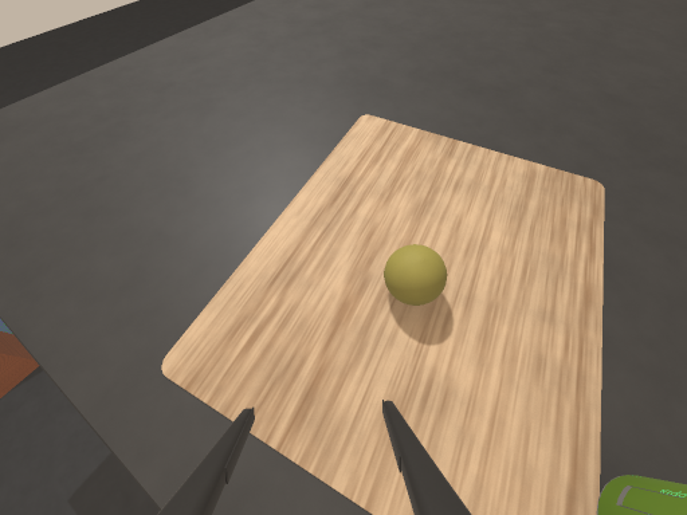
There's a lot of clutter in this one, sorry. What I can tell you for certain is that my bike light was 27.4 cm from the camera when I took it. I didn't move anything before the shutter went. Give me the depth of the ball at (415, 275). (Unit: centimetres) 22.6 cm
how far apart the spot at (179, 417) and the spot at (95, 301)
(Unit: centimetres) 15.2 cm
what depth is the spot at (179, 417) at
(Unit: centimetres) 22 cm
